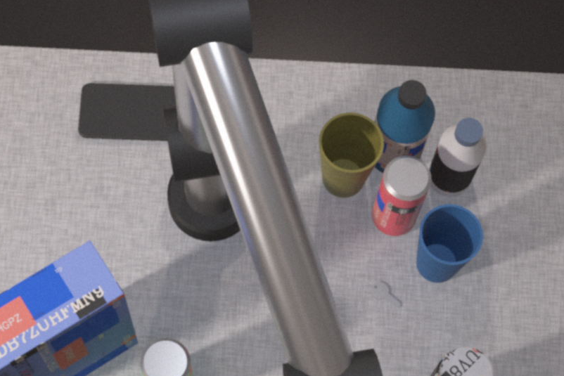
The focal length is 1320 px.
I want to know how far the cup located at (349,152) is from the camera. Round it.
1.57 m.
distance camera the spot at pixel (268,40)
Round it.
2.43 m.
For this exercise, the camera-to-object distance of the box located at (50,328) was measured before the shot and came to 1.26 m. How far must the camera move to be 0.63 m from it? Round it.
0.63 m.
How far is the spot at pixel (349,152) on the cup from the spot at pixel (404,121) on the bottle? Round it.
0.12 m.
